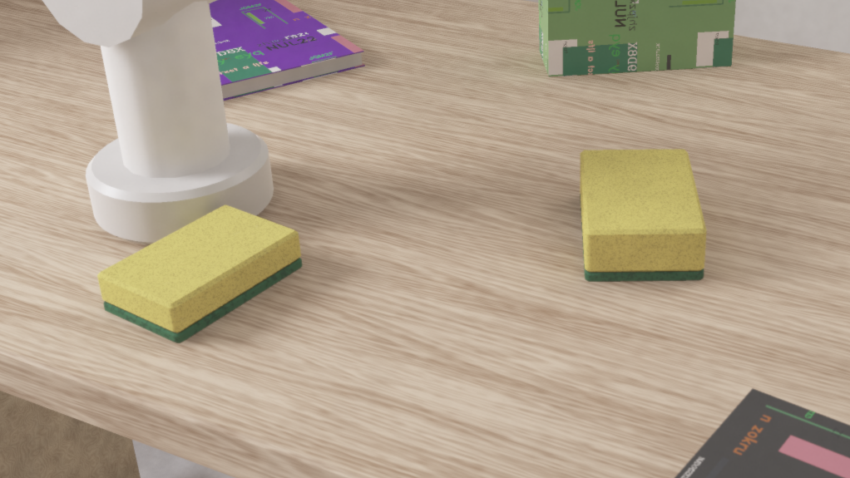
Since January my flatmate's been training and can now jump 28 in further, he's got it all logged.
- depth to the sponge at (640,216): 27 in.
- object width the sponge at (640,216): 3 in.
